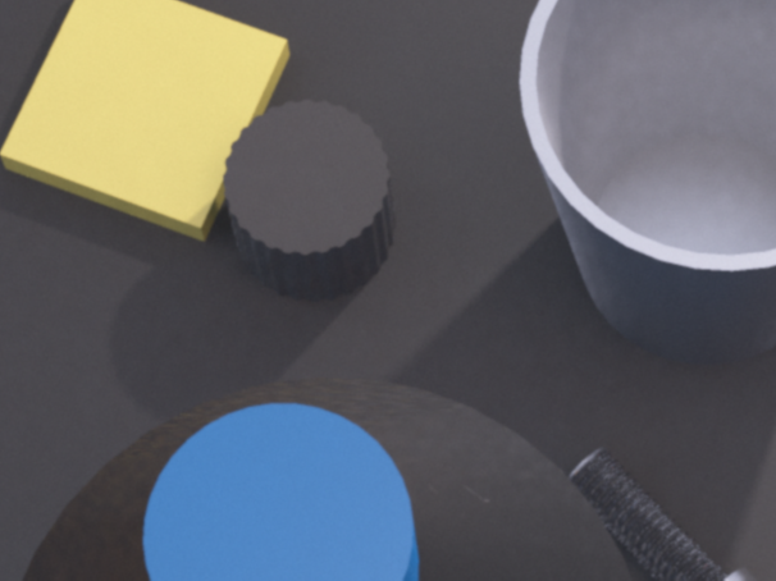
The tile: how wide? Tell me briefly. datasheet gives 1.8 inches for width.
That's given as 1.8 inches.

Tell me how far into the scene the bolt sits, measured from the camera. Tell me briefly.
It's 26.2 inches away.

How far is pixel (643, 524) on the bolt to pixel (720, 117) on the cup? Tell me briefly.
3.6 inches

